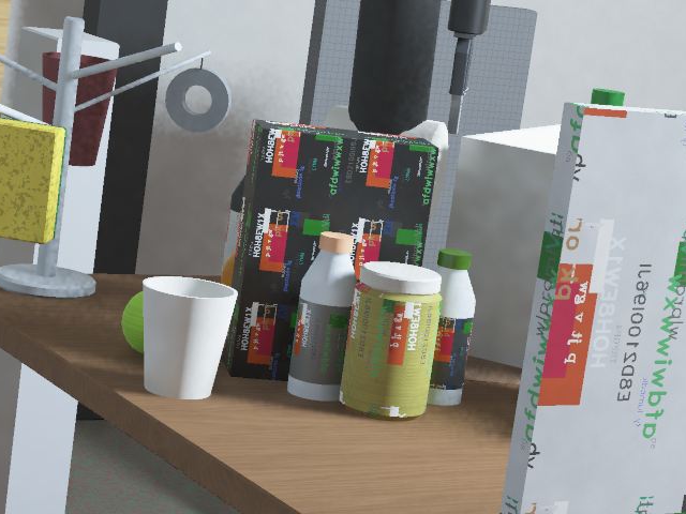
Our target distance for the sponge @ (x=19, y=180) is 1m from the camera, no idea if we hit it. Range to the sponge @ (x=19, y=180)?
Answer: About 1.98m.
